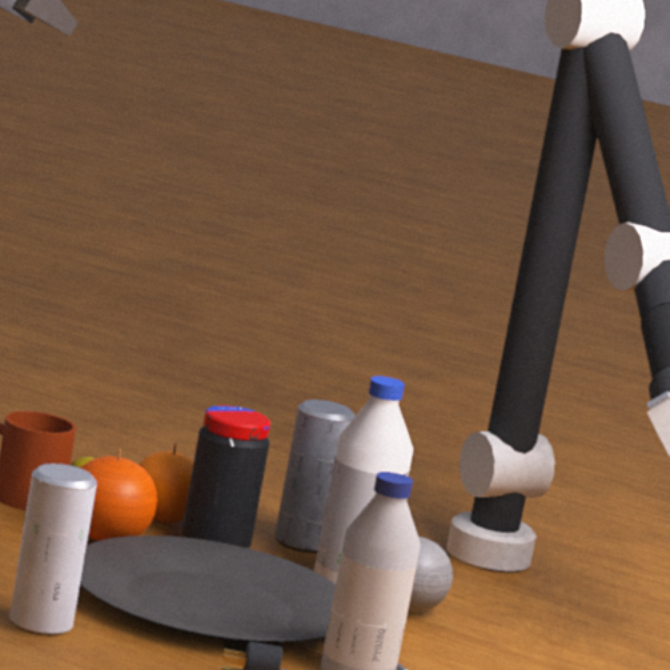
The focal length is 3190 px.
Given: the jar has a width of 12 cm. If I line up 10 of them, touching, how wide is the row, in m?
1.2 metres.
